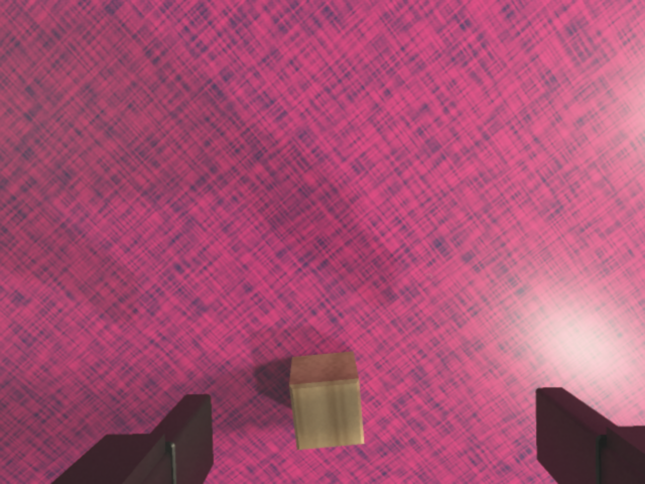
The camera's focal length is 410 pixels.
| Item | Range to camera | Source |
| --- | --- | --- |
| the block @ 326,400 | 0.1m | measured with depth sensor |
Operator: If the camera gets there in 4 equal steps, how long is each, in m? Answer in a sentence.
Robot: That comes to 0.025m.
